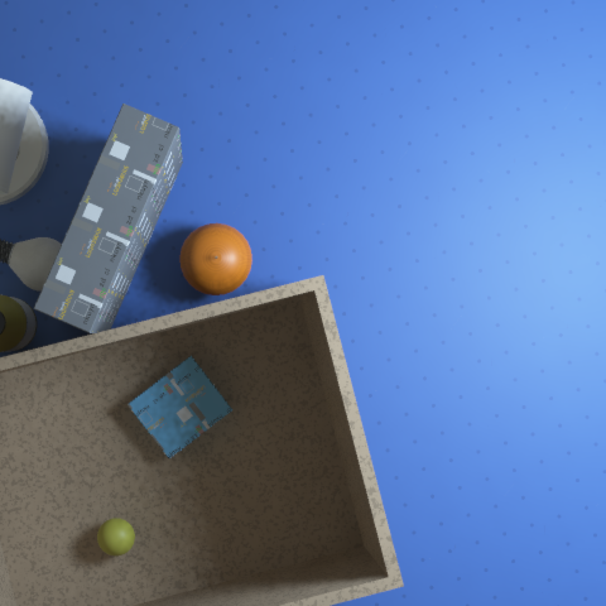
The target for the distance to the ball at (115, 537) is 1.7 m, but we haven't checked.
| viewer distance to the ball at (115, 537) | 1.62 m |
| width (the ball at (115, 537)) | 0.04 m |
